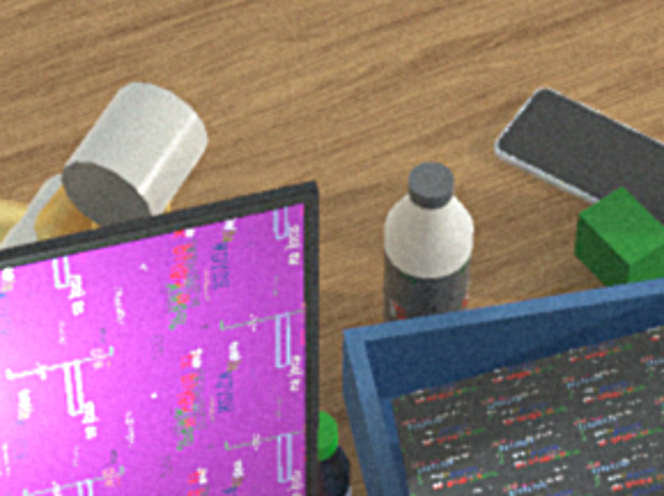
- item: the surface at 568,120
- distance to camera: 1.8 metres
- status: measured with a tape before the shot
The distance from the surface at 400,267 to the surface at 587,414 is 0.15 metres.
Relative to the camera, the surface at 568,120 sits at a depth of 1.8 metres.
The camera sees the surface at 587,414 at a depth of 1.55 metres.
